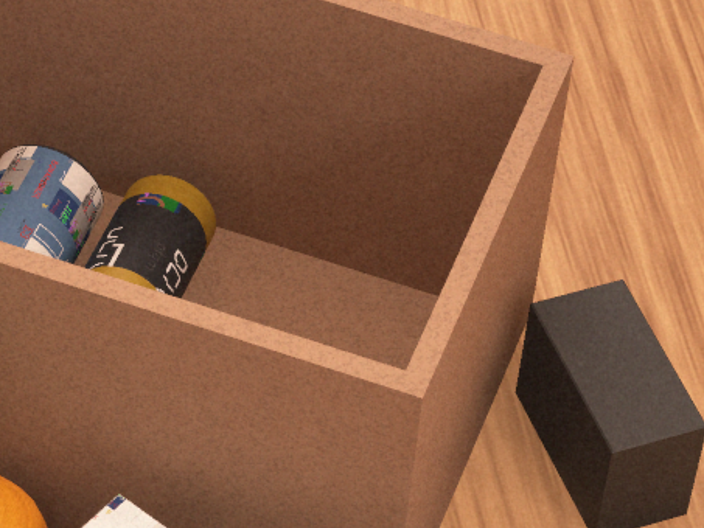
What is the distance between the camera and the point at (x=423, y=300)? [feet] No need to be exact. 5
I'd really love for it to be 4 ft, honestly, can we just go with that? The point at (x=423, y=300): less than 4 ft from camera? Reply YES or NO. NO
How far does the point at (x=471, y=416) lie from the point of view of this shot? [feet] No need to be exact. 5
